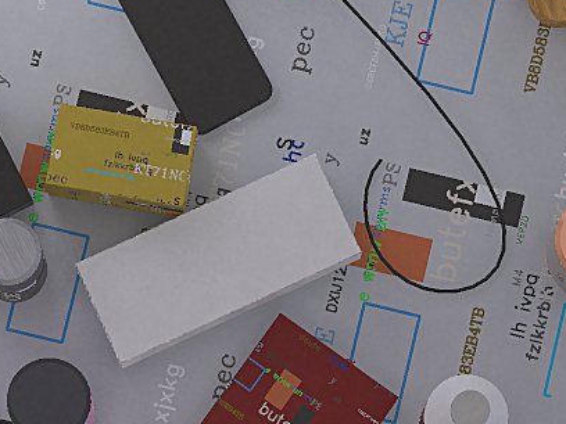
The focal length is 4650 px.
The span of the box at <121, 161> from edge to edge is 0.07 m.
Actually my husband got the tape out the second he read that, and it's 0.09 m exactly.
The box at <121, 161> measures 0.09 m across.
